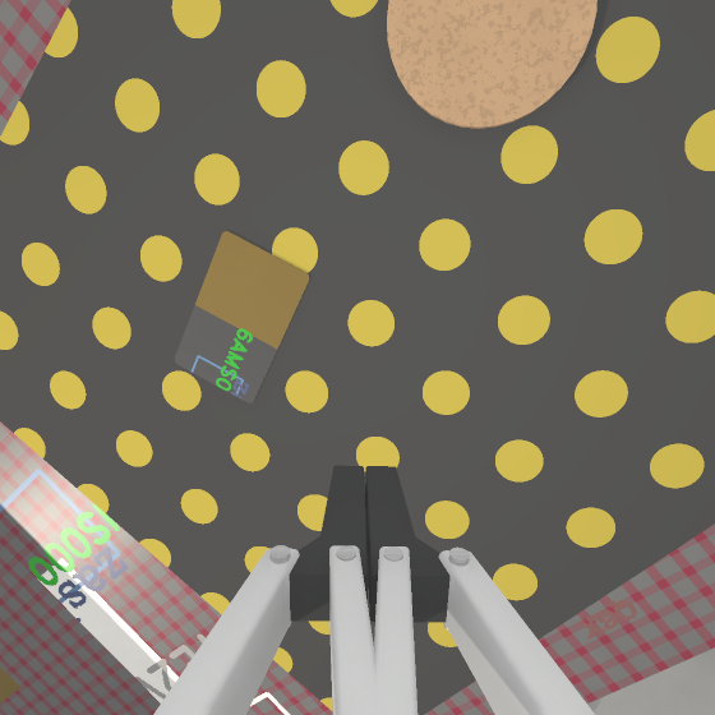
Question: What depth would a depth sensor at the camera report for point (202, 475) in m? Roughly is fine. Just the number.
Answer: 0.31

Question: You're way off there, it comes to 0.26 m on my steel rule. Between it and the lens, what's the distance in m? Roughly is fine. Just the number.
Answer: 0.26

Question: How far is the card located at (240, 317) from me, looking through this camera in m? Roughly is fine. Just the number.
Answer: 0.23

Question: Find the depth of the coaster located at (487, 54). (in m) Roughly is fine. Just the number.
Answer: 0.18

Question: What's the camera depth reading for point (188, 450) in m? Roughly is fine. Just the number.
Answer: 0.26

